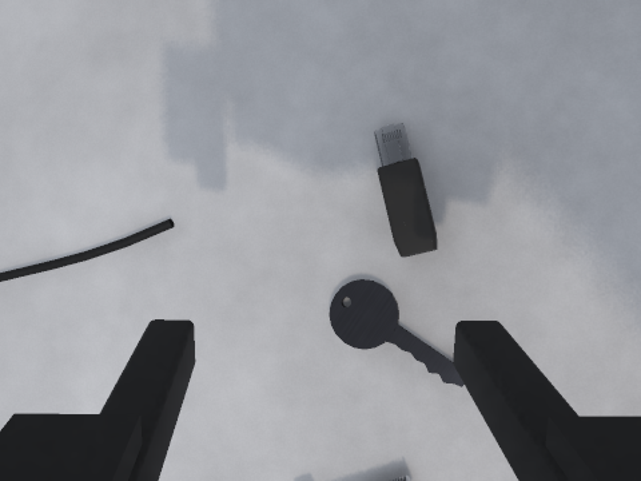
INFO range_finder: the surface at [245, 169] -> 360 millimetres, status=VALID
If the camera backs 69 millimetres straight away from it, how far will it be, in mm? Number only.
429
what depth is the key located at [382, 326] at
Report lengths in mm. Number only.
330
